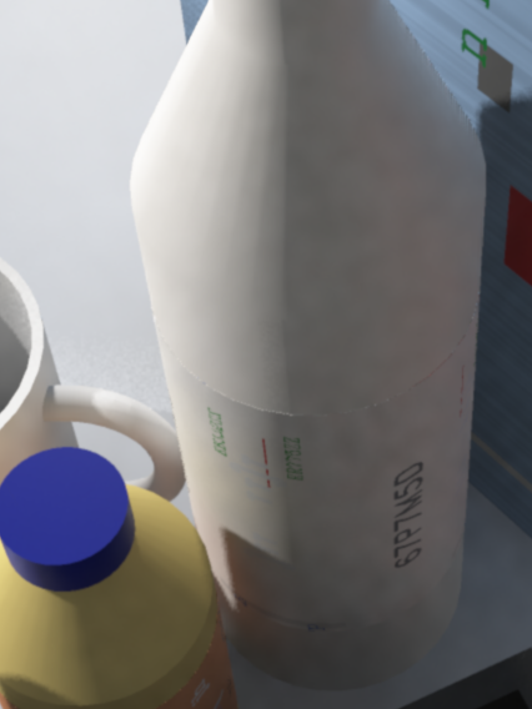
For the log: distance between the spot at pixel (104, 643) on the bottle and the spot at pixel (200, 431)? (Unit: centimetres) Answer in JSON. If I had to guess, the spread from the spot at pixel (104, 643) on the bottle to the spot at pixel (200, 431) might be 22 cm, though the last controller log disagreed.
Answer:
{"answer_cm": 5}
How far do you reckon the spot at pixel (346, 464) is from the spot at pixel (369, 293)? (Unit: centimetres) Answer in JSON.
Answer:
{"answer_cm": 6}
